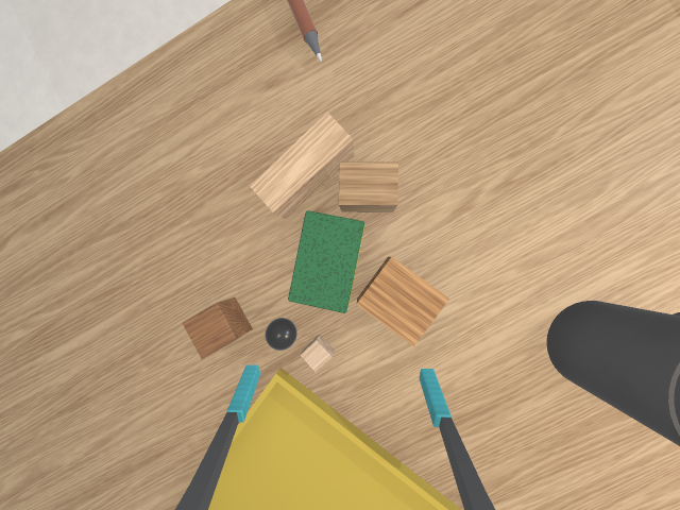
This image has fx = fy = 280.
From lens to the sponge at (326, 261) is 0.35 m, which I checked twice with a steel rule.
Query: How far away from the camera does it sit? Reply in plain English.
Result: 0.35 m from the camera.
